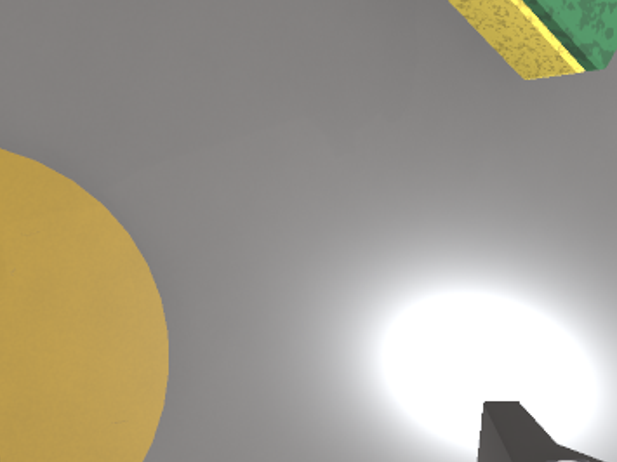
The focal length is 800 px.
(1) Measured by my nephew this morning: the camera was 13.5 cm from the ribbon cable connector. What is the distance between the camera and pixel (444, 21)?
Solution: 21.9 cm
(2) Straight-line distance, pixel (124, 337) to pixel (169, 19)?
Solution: 7.2 cm
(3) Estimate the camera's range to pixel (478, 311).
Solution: 23.2 cm
